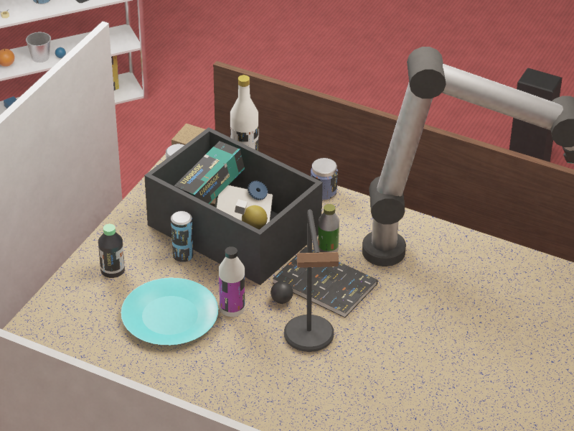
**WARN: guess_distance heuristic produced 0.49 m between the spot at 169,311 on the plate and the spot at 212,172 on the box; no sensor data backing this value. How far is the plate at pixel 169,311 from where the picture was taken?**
About 3.94 m

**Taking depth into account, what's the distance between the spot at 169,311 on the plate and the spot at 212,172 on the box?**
About 0.39 m

